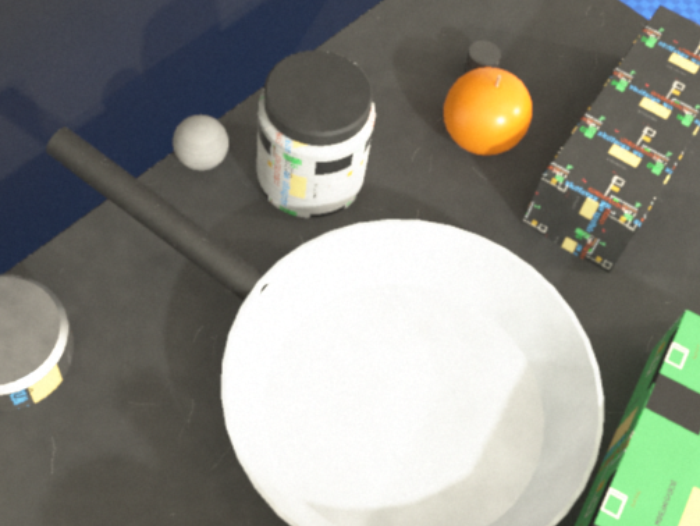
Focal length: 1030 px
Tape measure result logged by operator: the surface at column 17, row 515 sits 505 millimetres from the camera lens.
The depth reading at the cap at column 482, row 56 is 660 millimetres.
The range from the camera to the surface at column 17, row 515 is 505 millimetres.
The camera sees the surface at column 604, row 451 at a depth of 553 millimetres.
